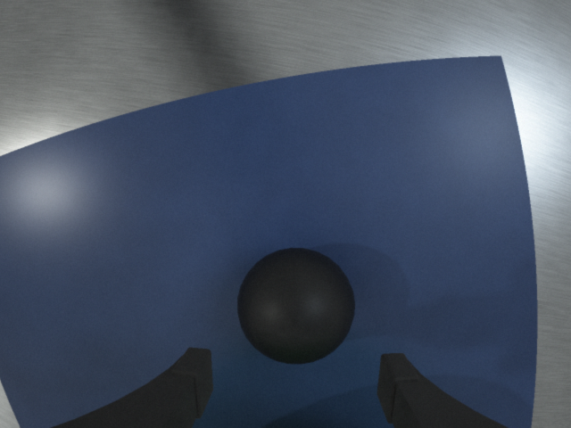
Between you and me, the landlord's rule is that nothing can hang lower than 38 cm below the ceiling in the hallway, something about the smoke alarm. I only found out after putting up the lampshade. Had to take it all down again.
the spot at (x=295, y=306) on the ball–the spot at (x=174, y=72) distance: 10.6 cm.
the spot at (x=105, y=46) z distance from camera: 14.5 cm.
